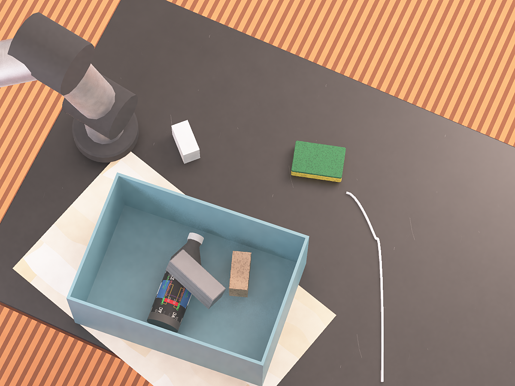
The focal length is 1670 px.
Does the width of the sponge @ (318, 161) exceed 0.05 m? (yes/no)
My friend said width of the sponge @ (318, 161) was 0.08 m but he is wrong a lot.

Yes.

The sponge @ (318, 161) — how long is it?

0.1 m.

